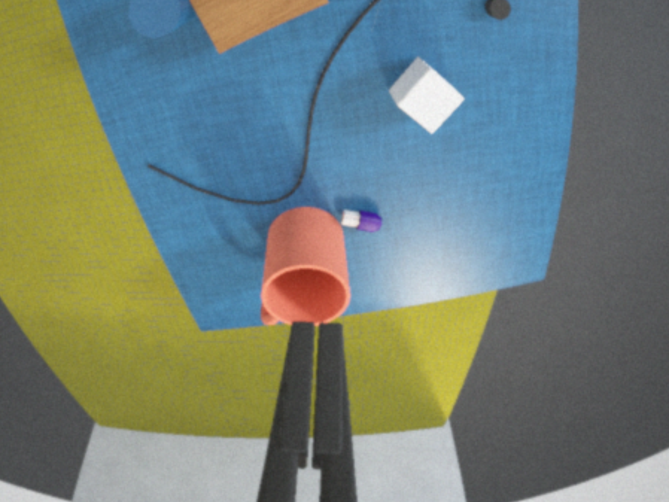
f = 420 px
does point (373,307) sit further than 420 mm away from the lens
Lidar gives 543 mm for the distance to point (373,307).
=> yes
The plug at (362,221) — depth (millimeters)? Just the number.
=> 433
